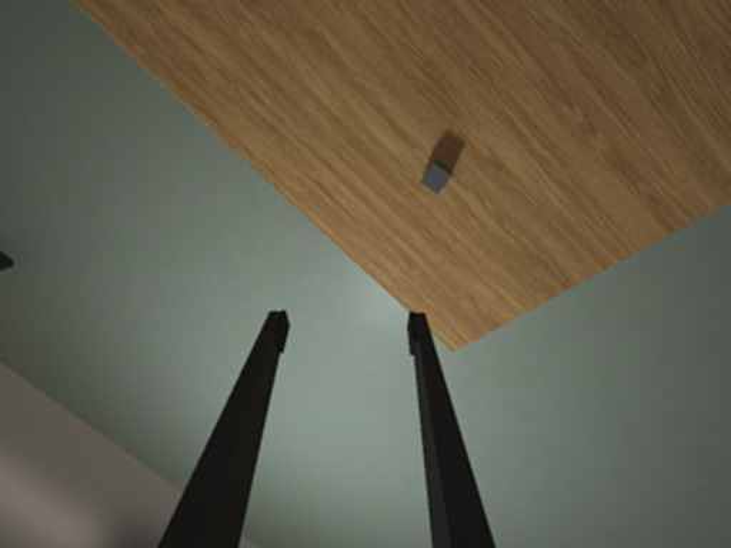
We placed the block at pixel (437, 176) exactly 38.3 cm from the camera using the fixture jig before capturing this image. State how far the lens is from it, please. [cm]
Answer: 38.3 cm
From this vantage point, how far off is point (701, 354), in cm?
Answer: about 99.8 cm
